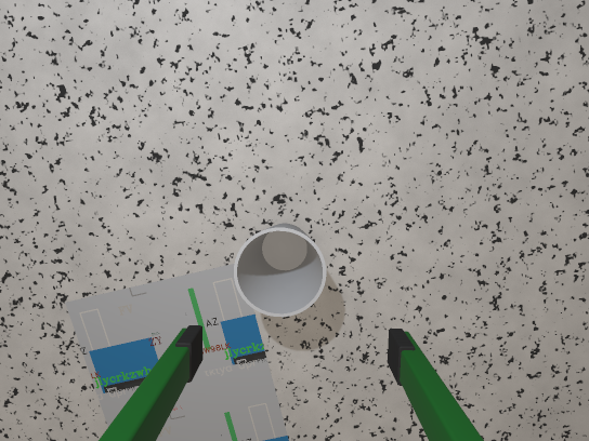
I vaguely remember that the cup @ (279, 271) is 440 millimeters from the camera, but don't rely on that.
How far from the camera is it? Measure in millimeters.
About 385 millimeters.
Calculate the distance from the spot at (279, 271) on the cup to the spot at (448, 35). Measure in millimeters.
About 307 millimeters.
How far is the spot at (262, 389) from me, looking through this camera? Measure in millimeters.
About 418 millimeters.
